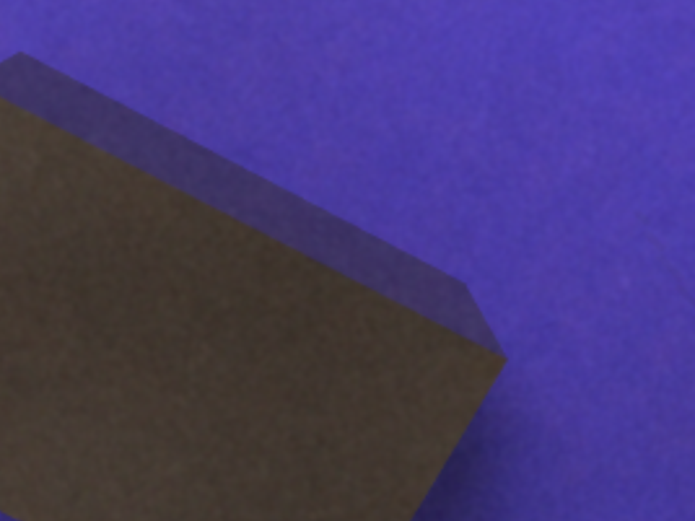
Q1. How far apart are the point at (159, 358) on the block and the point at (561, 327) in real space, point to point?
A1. 48 millimeters

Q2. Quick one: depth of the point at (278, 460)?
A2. 116 millimeters

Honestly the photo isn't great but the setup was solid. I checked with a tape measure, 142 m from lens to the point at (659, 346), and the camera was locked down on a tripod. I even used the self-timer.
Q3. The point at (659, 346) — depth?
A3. I think there's been a mix-up: it looks like 142 millimeters, not 142 m.

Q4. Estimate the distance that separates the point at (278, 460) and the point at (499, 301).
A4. 35 millimeters

